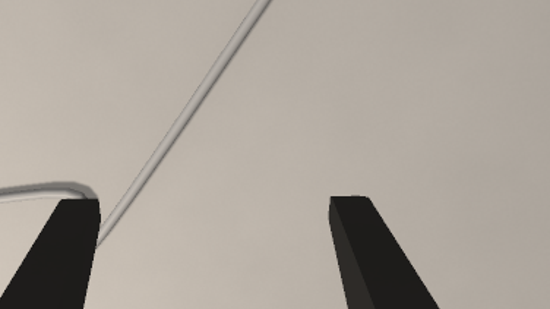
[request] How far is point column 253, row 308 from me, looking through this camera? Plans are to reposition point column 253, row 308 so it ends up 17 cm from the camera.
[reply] 19.7 cm
